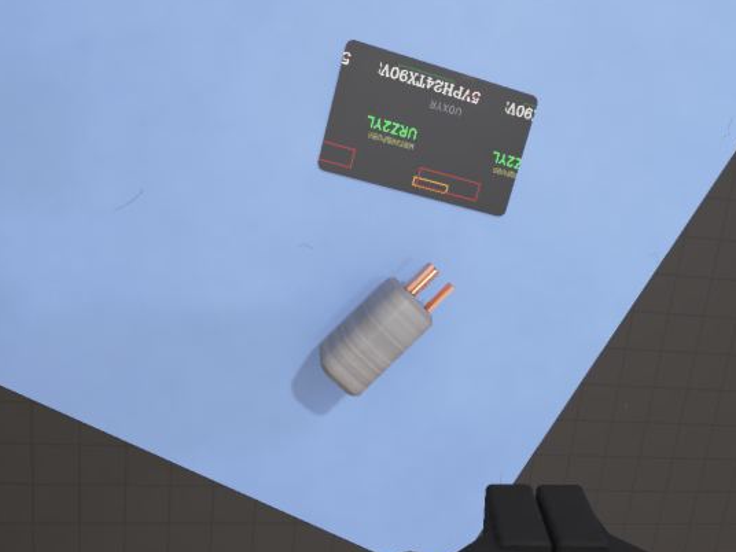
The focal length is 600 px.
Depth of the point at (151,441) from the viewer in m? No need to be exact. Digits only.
0.27
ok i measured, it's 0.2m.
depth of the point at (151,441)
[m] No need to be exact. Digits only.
0.2
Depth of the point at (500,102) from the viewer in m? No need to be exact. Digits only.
0.19
